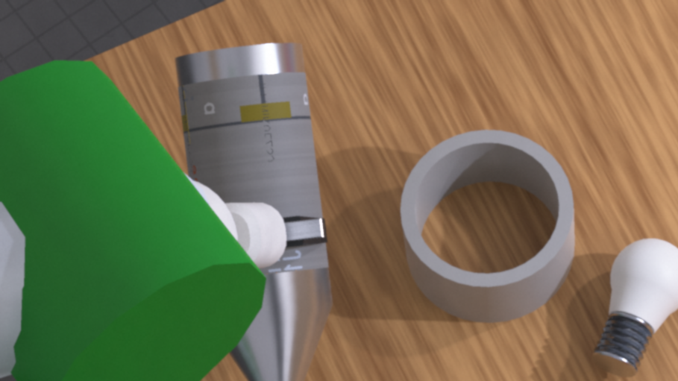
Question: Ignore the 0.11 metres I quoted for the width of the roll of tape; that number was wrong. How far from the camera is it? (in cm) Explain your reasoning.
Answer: True size ~ 9.0 cm
Opposite edges: (403, 234), (573, 217)
Size in the image = sqrt((573 - 403)**2 + (234 - 217)**2) = 171 px
Focal length ~ 3290 px
Depth = focal length * true size / size in the image = 3290 * 9.0 / 171 = 173.2 cm
